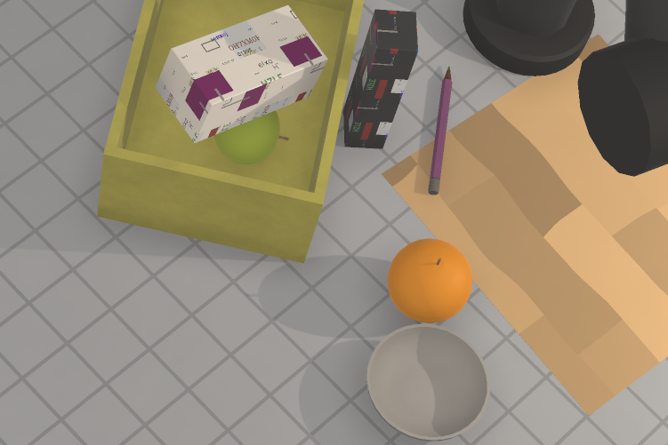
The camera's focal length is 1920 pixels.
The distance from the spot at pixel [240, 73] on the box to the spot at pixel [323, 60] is 0.09 meters.
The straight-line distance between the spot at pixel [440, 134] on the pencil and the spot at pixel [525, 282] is 0.17 meters.
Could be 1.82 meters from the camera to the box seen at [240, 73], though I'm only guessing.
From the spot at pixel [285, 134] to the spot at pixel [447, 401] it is 0.31 meters.
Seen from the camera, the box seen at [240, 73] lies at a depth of 1.74 meters.
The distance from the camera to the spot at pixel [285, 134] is 1.88 meters.
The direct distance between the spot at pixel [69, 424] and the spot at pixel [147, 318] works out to 0.13 meters.
